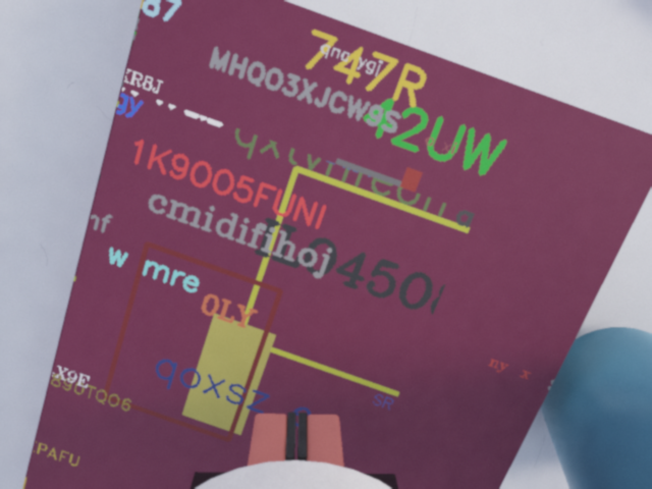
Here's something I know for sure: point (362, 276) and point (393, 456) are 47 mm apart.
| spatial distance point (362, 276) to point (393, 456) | 47 mm |
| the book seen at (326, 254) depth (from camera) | 129 mm |
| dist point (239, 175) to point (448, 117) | 47 mm |
